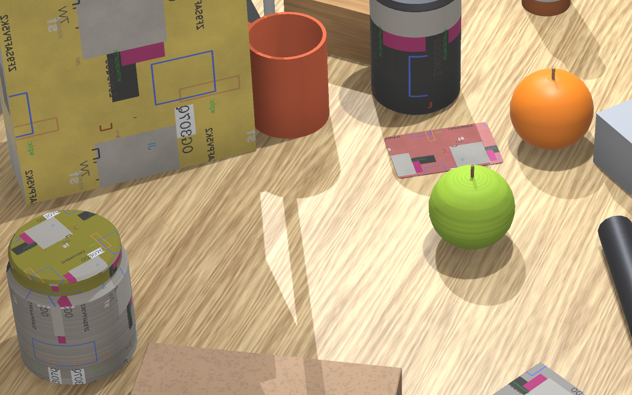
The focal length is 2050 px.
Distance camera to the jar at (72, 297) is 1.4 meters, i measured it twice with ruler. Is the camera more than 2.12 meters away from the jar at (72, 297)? No.
